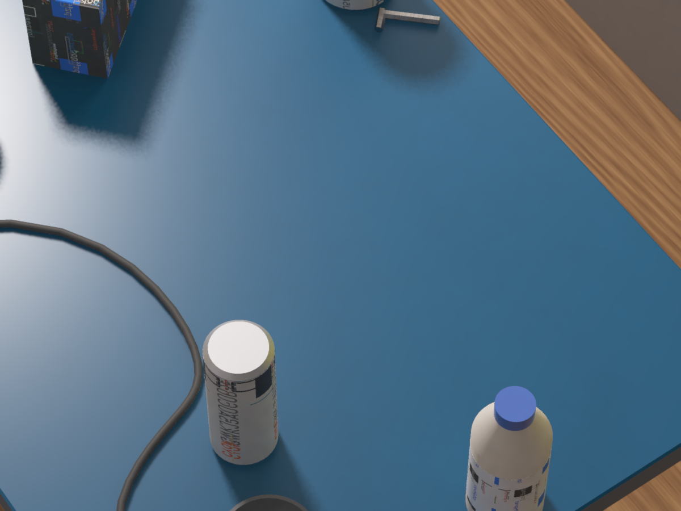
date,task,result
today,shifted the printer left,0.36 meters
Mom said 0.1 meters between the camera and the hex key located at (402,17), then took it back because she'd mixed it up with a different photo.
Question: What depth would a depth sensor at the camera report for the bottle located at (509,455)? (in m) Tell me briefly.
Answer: It's 1.84 meters away.

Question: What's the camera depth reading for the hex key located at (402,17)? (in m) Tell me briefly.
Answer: Estimated at 2.2 meters.

